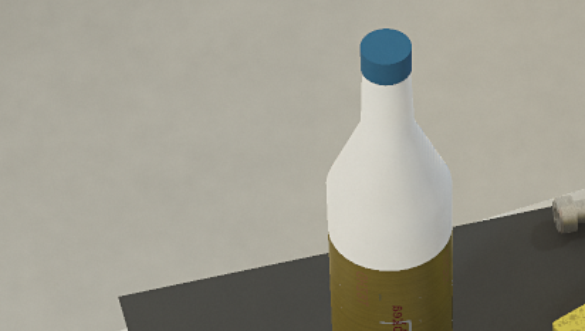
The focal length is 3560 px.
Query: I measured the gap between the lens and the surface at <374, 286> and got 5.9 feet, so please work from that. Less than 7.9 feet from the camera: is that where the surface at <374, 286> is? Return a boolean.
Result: True
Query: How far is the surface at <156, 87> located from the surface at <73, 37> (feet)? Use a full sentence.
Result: The 3D distance between the surface at <156, 87> and the surface at <73, 37> comes to 0.3 feet.
